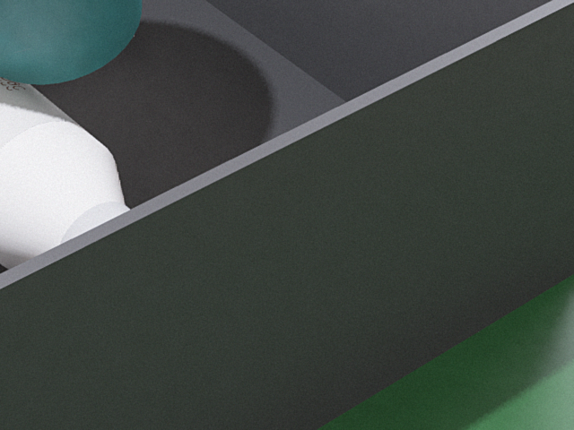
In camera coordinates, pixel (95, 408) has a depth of 51.2 cm.
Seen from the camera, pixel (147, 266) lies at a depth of 49.5 cm.
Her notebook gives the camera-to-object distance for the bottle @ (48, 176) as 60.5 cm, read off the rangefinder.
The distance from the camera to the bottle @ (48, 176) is 60.5 cm.
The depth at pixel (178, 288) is 50.8 cm.
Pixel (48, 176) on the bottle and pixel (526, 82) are 15.1 cm apart.
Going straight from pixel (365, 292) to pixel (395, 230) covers 2.1 cm.
